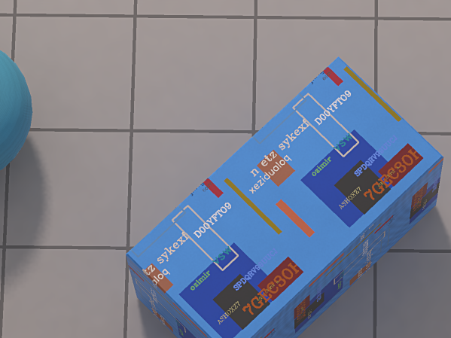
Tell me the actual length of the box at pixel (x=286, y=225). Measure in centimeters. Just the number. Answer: 14.5
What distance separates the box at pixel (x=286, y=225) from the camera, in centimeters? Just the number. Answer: 110.9
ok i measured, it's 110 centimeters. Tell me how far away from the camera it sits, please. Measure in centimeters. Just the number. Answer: 110
